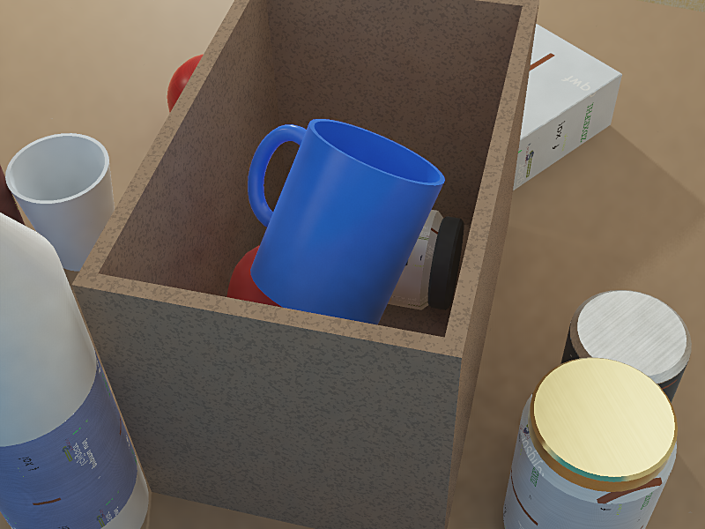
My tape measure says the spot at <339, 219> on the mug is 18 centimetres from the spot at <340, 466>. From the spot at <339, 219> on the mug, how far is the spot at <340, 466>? 18 centimetres
